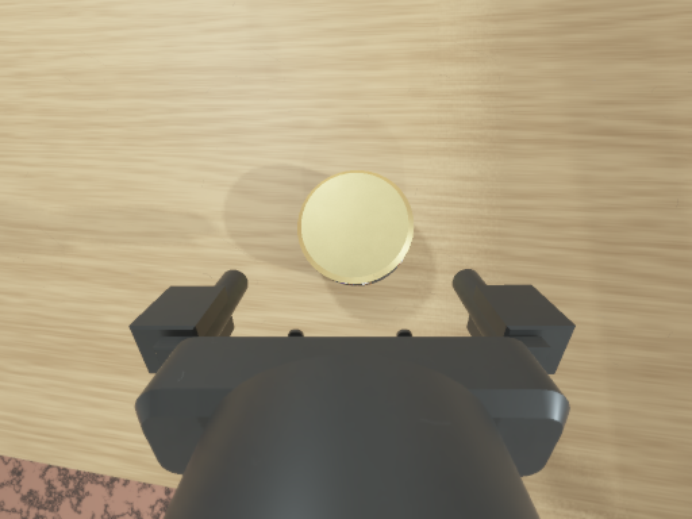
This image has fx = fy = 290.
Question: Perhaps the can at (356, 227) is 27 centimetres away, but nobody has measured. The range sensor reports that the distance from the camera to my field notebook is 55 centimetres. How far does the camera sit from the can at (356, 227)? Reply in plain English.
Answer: The camera sees the can at (356, 227) at a depth of 20.4 centimetres.

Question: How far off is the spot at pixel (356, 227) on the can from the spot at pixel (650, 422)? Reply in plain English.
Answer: The Euclidean distance from the spot at pixel (356, 227) on the can to the spot at pixel (650, 422) measures 24.1 centimetres.

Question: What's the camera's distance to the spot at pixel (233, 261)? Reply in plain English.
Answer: The spot at pixel (233, 261) is at a depth of 24.8 centimetres.

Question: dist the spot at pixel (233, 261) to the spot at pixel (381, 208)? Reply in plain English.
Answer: From the spot at pixel (233, 261) to the spot at pixel (381, 208) it is 13.6 centimetres.

